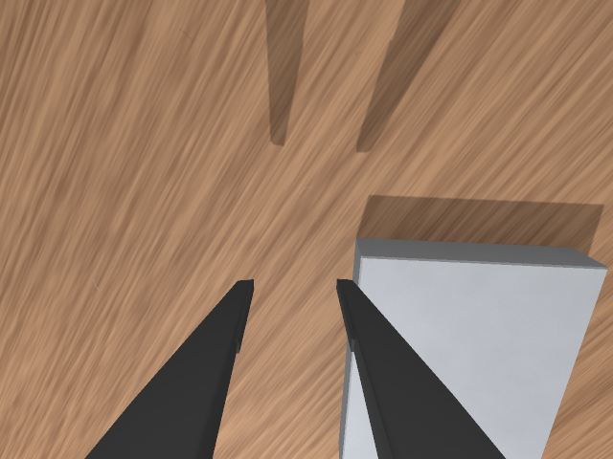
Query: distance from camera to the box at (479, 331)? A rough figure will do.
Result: About 17 cm
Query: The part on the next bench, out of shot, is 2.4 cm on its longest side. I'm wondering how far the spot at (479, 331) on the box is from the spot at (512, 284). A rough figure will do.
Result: About 3 cm
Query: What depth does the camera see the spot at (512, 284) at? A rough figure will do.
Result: About 16 cm
